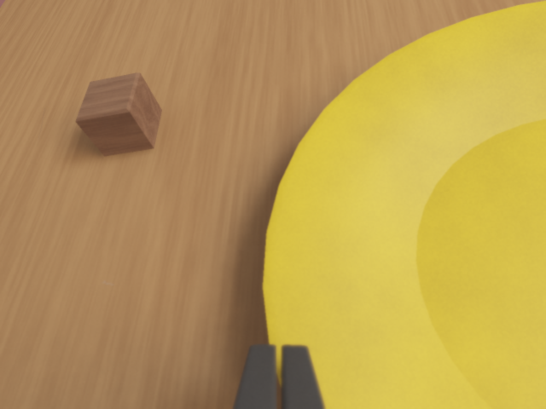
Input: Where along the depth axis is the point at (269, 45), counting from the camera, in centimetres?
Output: 21.6 cm
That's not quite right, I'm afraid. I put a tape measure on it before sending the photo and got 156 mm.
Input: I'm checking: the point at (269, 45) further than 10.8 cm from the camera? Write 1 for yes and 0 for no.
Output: 1
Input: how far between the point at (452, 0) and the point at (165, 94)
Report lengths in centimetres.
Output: 10.7 cm
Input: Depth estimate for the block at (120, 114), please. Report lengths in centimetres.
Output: 12.5 cm
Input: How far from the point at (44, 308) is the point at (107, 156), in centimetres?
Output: 5.3 cm
